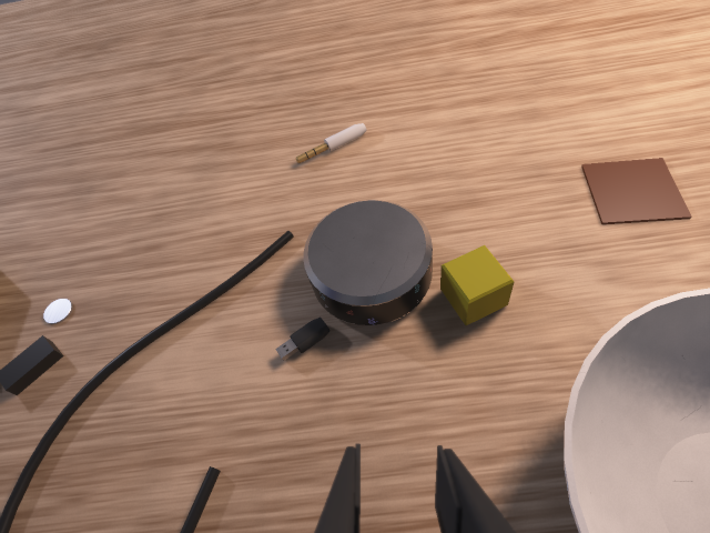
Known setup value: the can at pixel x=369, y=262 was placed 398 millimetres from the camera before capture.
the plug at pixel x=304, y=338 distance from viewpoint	404 millimetres.
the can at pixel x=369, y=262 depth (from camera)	398 millimetres.
